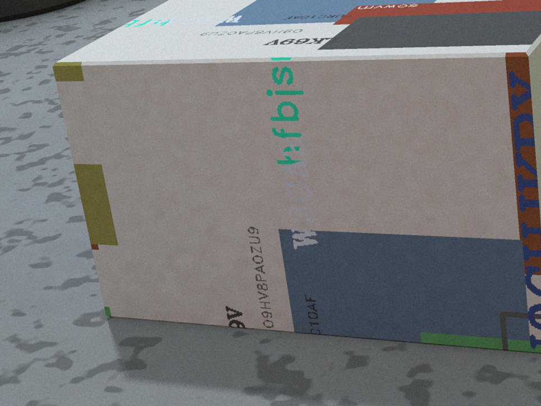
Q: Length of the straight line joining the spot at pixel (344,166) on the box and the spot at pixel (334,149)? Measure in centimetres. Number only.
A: 0.5
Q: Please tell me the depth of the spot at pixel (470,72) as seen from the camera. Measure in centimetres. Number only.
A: 28.6
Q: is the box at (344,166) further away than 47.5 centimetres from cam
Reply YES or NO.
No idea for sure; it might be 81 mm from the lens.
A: NO
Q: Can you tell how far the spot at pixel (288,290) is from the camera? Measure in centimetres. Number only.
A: 33.1
